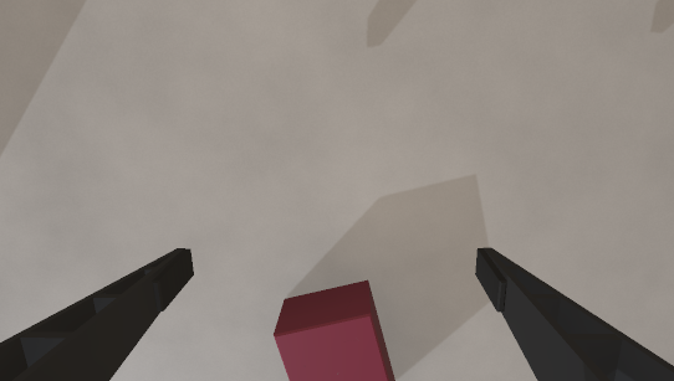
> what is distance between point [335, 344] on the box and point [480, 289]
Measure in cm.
7.8 cm.
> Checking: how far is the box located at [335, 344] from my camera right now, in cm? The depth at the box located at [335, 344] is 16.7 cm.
16.7 cm.
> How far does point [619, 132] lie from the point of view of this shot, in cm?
16.4 cm.
